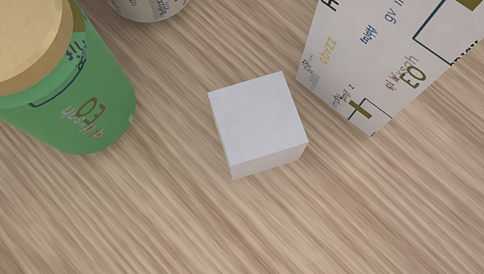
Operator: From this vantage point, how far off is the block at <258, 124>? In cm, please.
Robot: 21.8 centimetres
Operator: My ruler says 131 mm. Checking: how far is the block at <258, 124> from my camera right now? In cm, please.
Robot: 13.1 centimetres
